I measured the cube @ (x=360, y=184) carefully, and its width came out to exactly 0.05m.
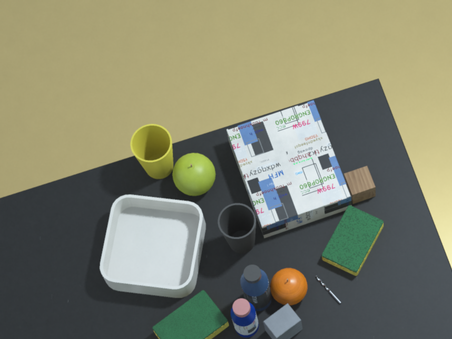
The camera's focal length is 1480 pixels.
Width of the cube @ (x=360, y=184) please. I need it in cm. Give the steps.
Actual span ≈ 5.0 cm (from the question)
There's nothing to calculate: the width is 5.0 cm.
